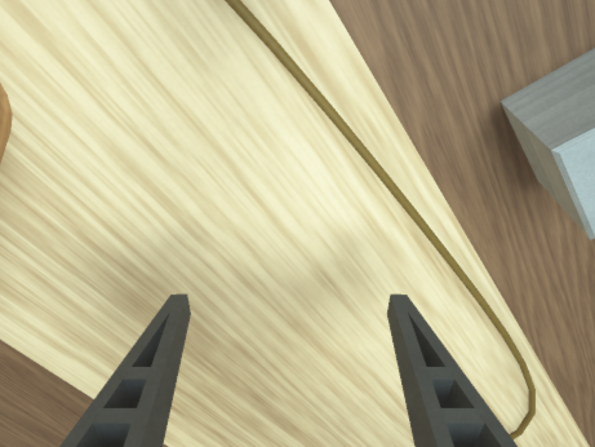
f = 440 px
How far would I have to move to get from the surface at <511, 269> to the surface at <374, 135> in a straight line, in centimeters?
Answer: Approximately 9 centimeters
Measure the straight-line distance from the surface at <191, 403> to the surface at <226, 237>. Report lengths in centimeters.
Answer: Approximately 12.3 centimeters
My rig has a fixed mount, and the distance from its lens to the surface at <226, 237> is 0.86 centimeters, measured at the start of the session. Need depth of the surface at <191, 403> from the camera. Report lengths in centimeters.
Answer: Approximately 25 centimeters
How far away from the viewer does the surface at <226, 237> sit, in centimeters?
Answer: 0.86 centimeters can't be right. It looks like about 17.8 centimeters.
